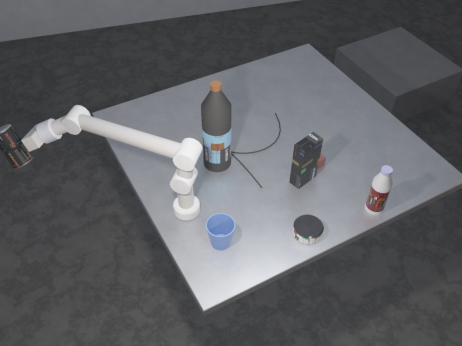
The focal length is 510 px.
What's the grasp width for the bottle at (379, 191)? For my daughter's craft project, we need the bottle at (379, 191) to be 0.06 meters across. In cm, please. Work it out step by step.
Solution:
Depth ~ 141.6 cm
Edges: (371, 187), (389, 193)
Size in pixels = sqrt((389 - 371)**2 + (193 - 187)**2) = 19 px
Physical size = depth * size in pixels / focal length = 141.6 * 19 / 510 = 5.3 cm
